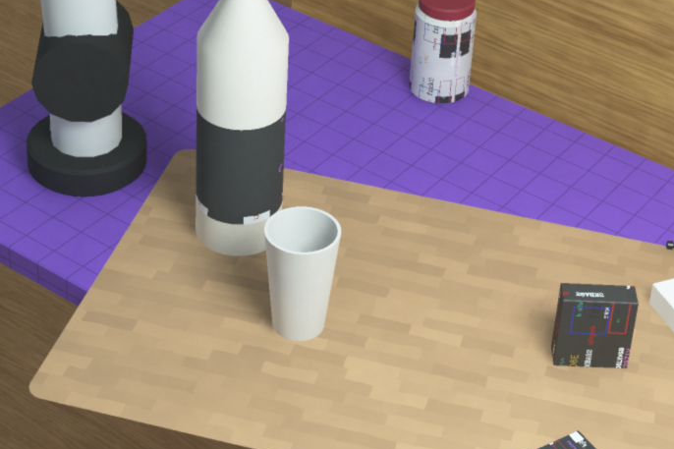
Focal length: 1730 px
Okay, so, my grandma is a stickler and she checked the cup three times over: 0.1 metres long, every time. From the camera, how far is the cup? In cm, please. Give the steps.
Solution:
Real span: about 10.0 cm (given)
Edge pixels: (302, 206), (302, 340)
Span in the image = 340 - 206 = 134 px
Distance = focal length * real span / span in the image = 1730 * 10.0 / 134 = 129.1 cm
